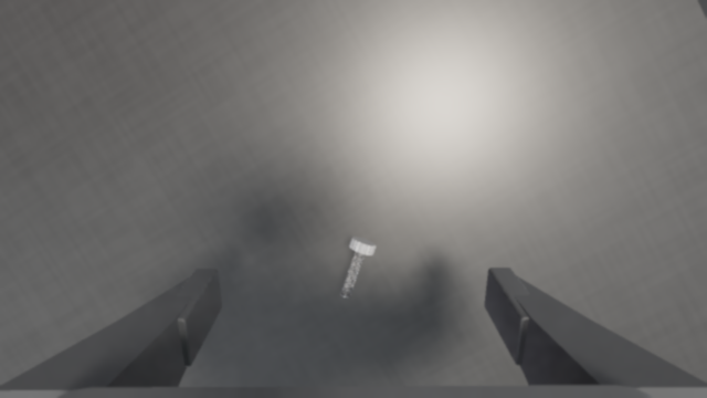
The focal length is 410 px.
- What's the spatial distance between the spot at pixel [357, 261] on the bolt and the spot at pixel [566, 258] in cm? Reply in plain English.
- A straight line from the spot at pixel [357, 261] on the bolt to the spot at pixel [566, 258] would be 11.9 cm long.
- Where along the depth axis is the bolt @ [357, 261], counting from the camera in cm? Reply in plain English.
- Relative to the camera, the bolt @ [357, 261] sits at a depth of 23.1 cm.
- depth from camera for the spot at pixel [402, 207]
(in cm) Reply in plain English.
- The spot at pixel [402, 207] is at a depth of 23.6 cm.
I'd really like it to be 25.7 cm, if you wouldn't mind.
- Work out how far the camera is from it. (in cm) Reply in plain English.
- The spot at pixel [402, 207] sits 23.6 cm from the camera.
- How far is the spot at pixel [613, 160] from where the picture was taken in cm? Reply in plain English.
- The spot at pixel [613, 160] sits 22.7 cm from the camera.
